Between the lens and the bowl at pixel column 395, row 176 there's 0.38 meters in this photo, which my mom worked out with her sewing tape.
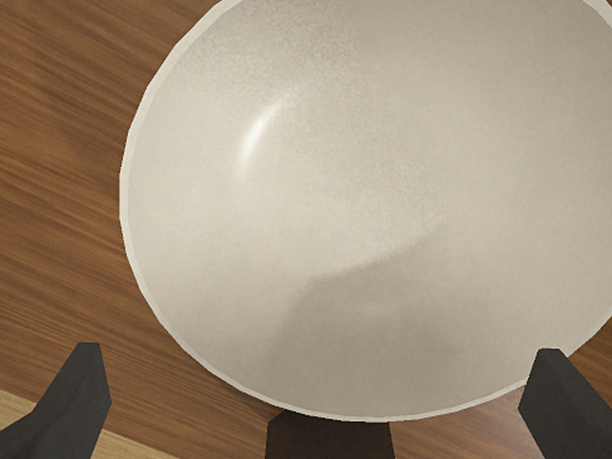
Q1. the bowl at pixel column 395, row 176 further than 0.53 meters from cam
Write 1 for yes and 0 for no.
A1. 0

